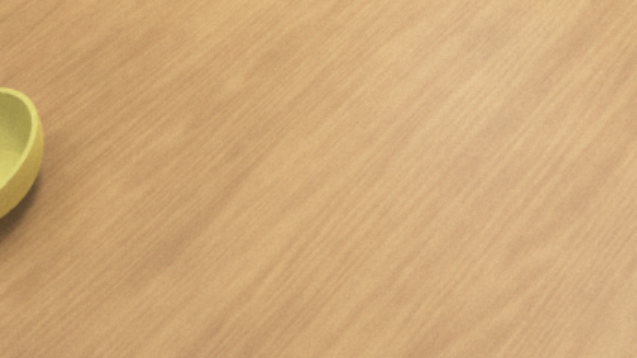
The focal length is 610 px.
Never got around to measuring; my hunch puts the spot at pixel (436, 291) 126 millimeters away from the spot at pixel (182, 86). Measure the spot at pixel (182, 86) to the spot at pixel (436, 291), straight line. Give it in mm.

179 millimetres

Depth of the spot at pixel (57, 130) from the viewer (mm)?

330 millimetres

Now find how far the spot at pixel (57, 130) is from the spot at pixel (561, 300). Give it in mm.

264 millimetres

